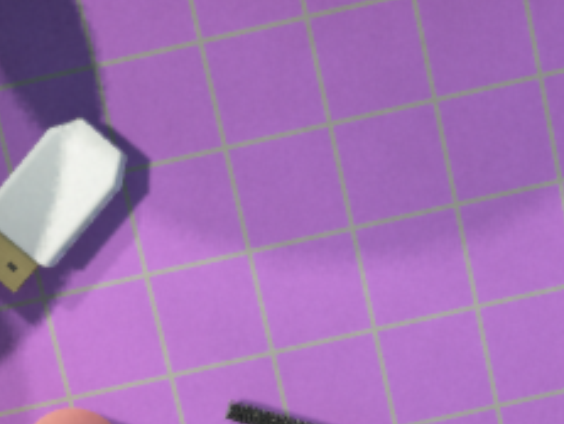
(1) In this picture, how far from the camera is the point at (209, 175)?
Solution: 6.7 inches
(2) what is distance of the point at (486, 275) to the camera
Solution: 6.9 inches
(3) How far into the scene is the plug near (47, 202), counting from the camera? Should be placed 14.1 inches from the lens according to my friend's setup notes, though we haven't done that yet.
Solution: 6.4 inches
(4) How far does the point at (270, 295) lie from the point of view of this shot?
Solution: 6.8 inches
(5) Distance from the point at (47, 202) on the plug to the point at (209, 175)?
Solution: 1.4 inches
